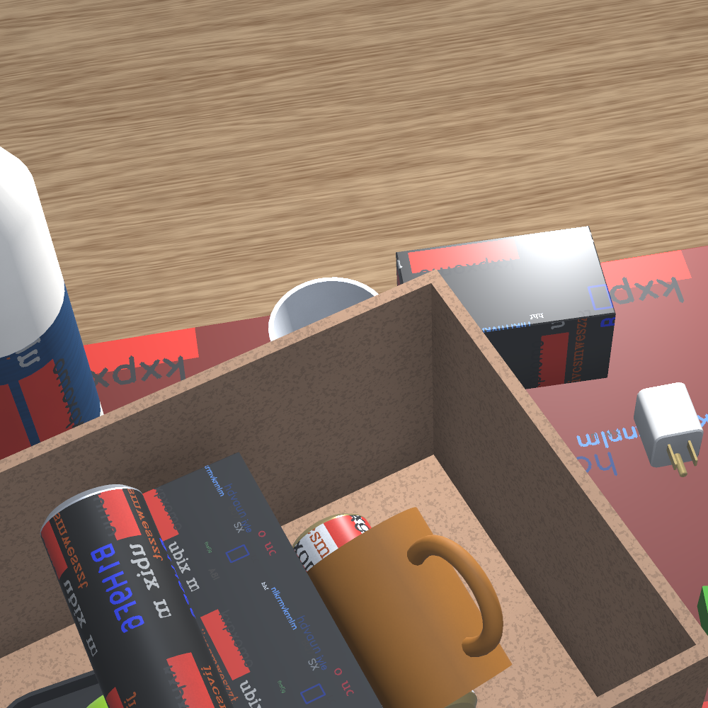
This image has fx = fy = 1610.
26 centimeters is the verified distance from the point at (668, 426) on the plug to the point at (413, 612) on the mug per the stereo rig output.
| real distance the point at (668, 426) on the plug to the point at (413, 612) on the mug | 26 centimeters. |
